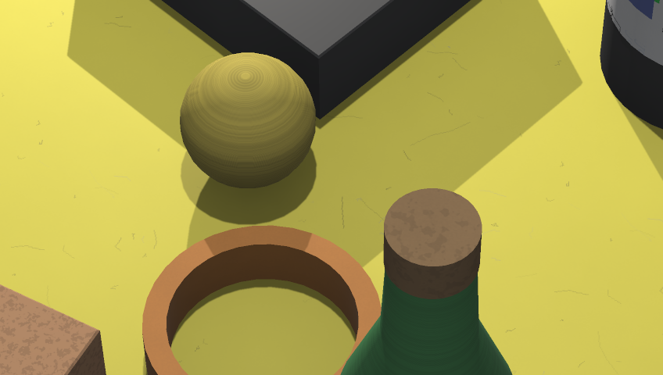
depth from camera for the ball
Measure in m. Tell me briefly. It's 1.052 meters away.
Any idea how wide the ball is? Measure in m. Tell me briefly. The ball: about 0.056 meters.
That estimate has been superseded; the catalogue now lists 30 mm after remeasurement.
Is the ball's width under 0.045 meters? Yep
